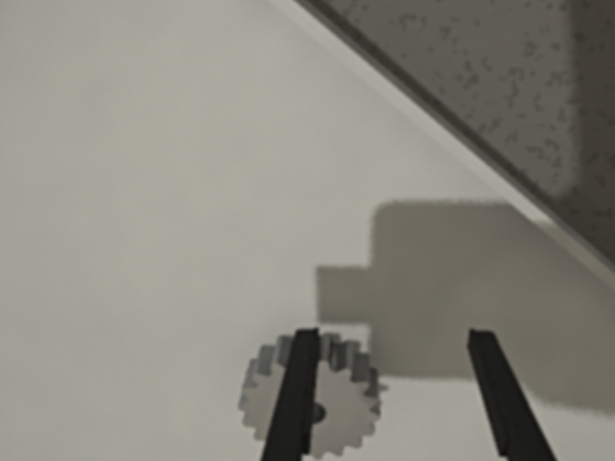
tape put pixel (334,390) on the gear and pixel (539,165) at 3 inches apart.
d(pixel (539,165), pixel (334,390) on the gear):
3 inches
